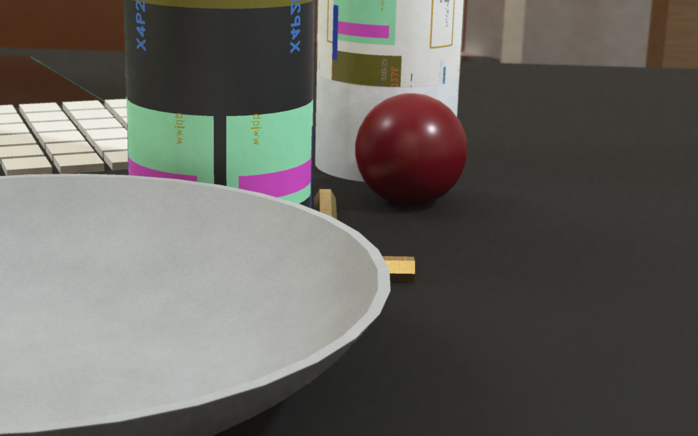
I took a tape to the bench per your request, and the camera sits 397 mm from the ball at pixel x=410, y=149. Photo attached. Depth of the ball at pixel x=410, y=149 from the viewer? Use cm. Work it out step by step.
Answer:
Distance from the camera = 39.7 cm (given)
Answer: 39.7 cm
